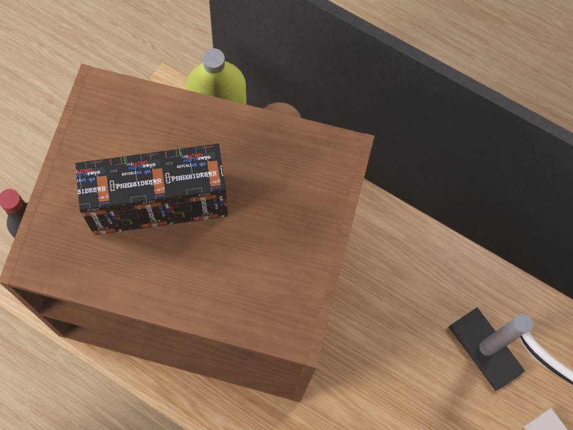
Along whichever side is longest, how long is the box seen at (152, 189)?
7 in.
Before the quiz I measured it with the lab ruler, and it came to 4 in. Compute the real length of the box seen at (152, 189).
4 in.
